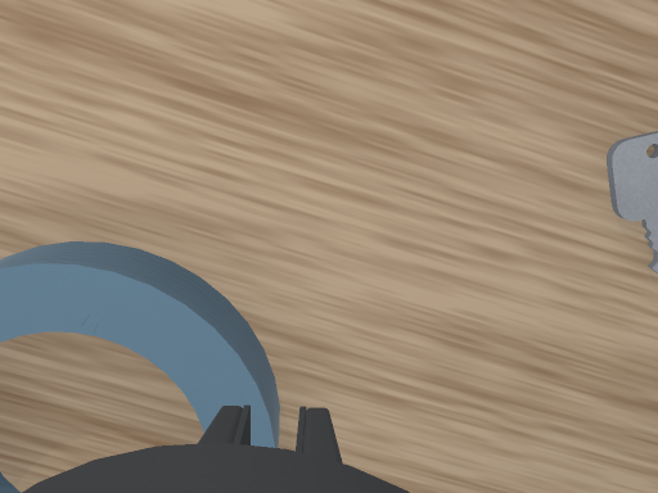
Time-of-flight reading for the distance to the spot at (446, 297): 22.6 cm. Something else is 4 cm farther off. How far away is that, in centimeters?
26.6 cm.
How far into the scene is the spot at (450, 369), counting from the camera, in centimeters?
23.3 cm.
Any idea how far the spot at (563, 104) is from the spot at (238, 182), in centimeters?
11.3 cm.
